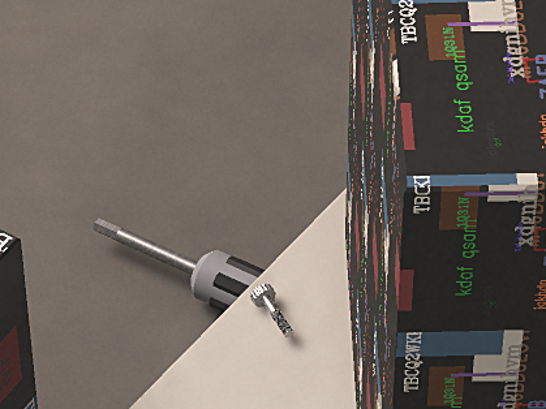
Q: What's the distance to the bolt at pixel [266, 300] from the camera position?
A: 83.1 cm
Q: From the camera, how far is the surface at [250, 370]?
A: 81.9 cm
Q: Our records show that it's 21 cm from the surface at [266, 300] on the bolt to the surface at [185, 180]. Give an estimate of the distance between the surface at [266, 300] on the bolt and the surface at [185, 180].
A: 21 cm
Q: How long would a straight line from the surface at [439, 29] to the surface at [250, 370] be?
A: 22 cm
